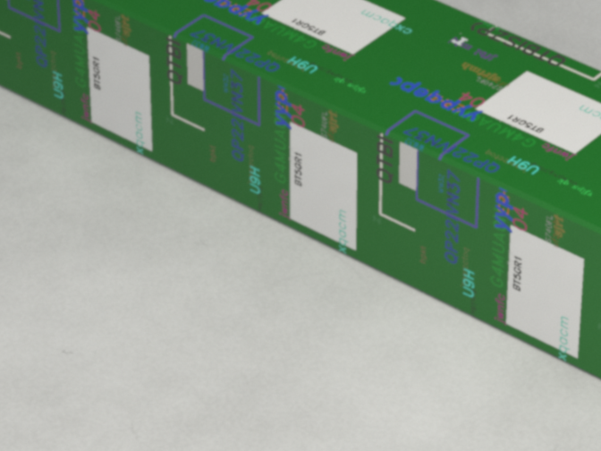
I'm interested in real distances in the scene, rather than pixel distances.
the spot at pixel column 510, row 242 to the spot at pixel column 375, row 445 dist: 0.049 m
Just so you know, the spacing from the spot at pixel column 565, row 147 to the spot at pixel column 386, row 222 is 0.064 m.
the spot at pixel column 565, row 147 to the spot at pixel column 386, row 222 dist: 0.064 m
